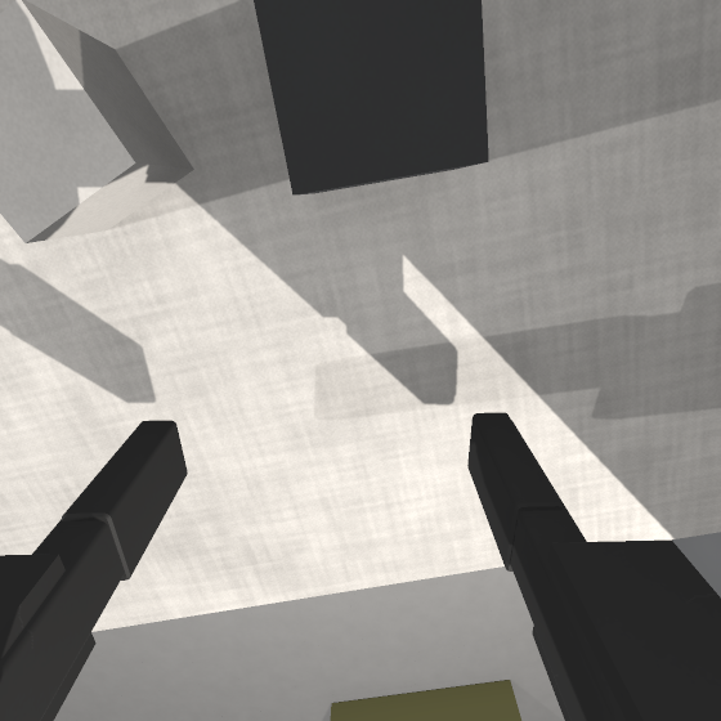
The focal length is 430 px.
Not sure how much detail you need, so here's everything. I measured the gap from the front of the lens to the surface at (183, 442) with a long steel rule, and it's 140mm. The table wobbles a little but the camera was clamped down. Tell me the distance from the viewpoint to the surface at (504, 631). 1470mm.
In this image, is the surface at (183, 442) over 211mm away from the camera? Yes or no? No.
